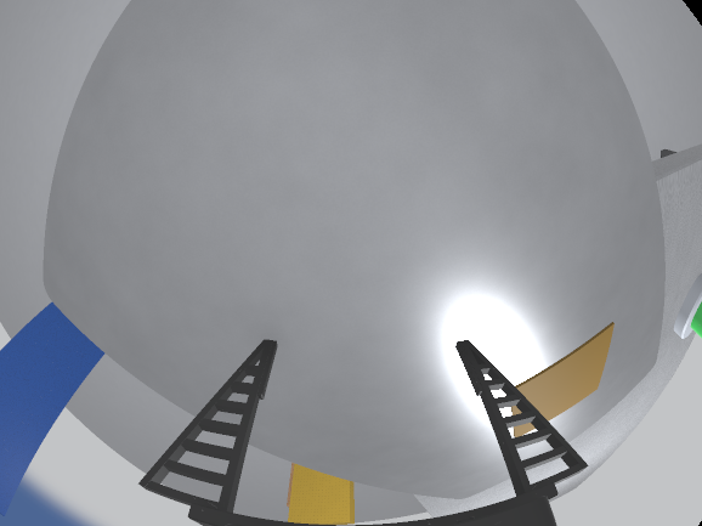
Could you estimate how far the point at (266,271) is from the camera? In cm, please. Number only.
11.8
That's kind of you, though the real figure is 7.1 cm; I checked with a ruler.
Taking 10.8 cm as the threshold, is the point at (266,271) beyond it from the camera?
no
